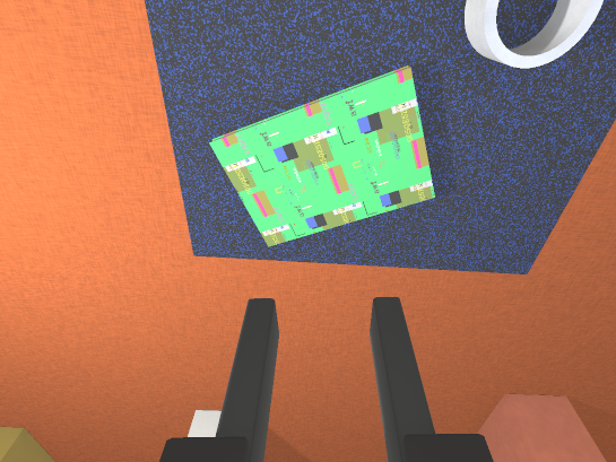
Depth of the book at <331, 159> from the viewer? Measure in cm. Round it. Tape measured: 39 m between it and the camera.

39 m can't be right. It looks like about 39cm.

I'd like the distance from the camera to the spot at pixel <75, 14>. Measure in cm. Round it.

90cm.

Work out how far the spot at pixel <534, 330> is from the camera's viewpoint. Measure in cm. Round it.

153cm.

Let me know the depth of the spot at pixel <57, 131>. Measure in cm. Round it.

108cm.

